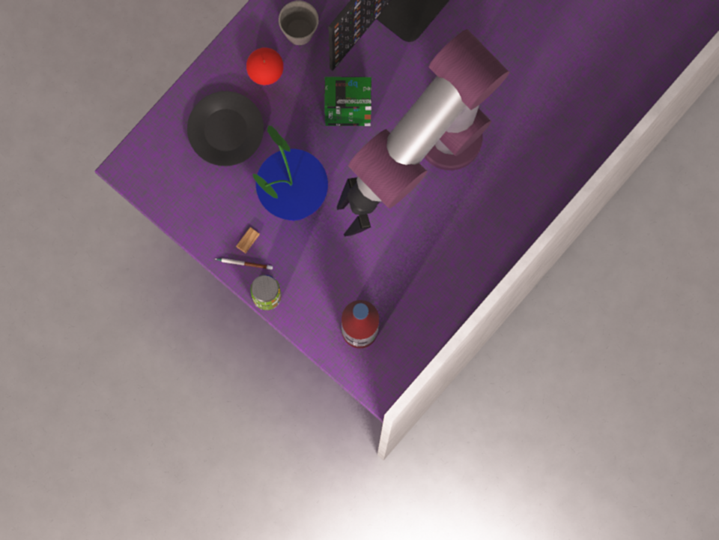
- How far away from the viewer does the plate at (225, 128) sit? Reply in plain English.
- It's about 4.86 meters away.
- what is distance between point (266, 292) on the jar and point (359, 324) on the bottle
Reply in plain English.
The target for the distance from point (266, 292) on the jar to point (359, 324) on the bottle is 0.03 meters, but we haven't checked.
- approx 0.24 meters
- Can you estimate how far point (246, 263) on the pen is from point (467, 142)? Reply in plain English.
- The distance is about 0.55 meters.
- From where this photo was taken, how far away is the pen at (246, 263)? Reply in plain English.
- Roughly 4.81 meters from the viewpoint.
